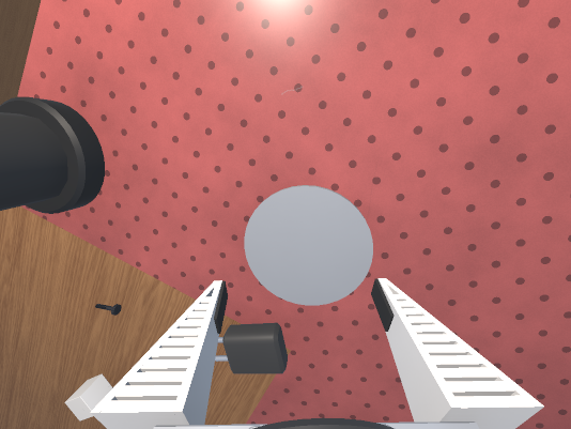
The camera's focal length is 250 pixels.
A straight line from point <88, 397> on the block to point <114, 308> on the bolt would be 0.106 metres long.
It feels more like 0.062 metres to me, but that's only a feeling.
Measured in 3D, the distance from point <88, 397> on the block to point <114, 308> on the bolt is 0.106 metres.
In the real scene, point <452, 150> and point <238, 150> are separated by 0.14 metres, point to point.
